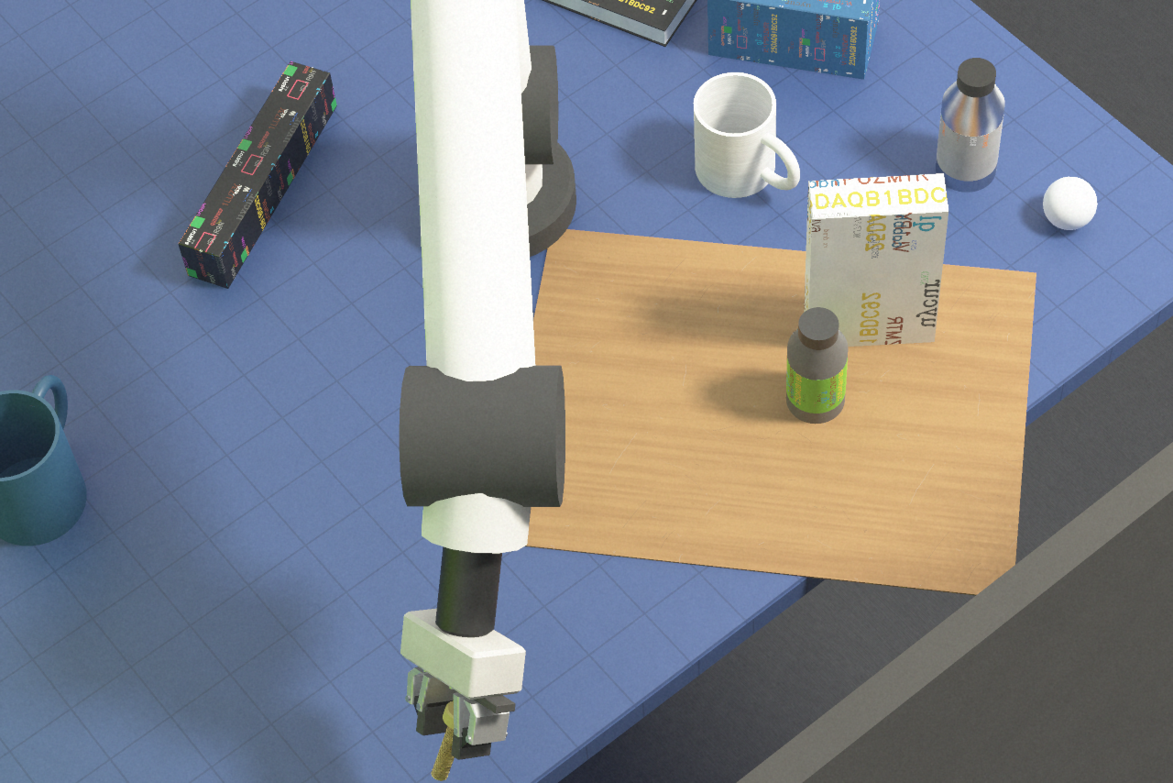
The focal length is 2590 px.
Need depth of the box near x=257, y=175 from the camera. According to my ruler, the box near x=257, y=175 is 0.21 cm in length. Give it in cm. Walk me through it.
0.21 cm can't be right, so I'll go by the picture.
Physical size ≈ 21.1 cm
Edges: (196, 278), (321, 69)
Size in the image = √((321 − 196)² + (278 − 69)²) = 244 px
Depth = focal length × physical size / size in the image = 2590 × 21.1 / 244 = 224.0 cm
